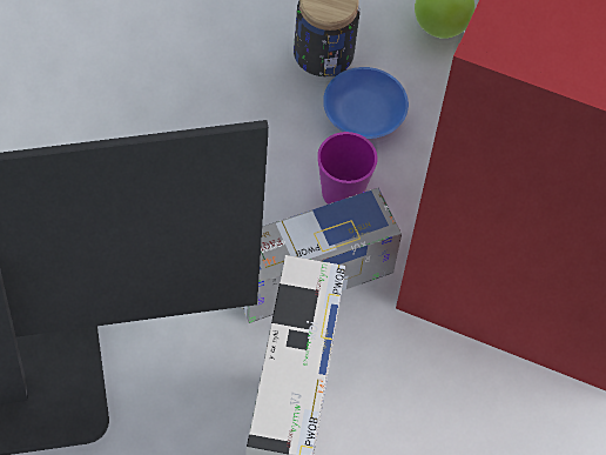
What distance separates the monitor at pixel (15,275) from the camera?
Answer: 1.55 metres
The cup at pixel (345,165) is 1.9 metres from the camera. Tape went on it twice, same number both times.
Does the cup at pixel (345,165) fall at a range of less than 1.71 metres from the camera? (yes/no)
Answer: no
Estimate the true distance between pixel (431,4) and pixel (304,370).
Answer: 0.65 metres
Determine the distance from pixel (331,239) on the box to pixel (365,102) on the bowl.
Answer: 0.25 metres
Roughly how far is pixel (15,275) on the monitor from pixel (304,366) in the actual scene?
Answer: 0.3 metres
